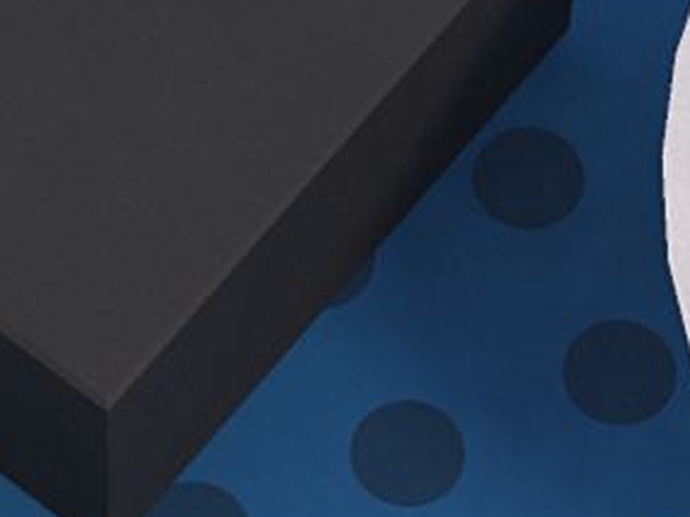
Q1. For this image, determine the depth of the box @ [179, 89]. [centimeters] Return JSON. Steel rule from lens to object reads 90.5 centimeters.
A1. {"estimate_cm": 90.5}

